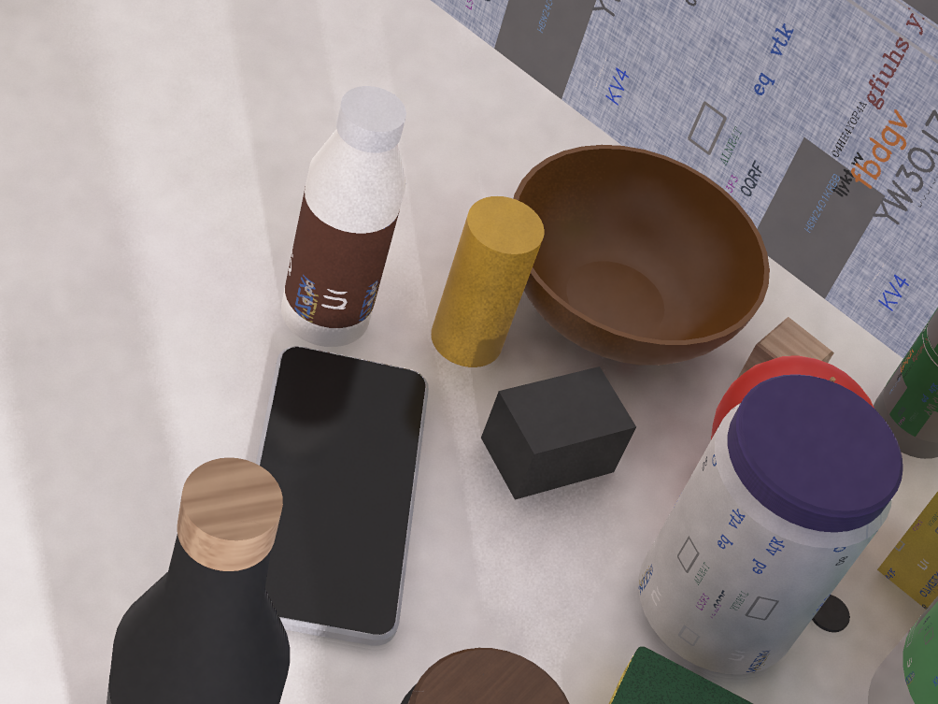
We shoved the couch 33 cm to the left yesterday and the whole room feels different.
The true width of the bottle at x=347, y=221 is 4.5 cm.
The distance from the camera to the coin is 80.9 cm.
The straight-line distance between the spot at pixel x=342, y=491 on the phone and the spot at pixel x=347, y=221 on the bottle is 12.7 cm.
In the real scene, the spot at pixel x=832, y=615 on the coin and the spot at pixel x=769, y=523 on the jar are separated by 14.5 cm, point to point.
